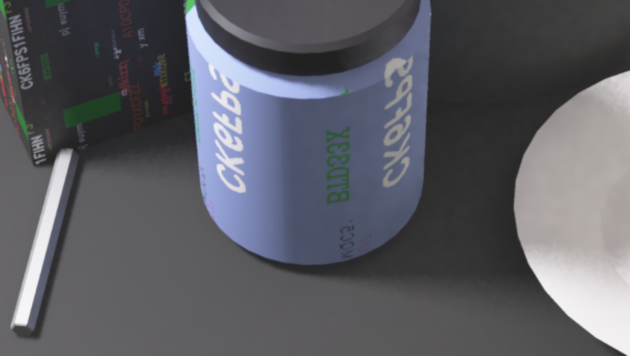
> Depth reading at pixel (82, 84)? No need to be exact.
About 29 inches
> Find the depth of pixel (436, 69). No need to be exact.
About 30 inches
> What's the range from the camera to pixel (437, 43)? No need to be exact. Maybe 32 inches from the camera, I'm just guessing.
About 30 inches
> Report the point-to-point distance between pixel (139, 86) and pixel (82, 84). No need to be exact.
About 1 inch
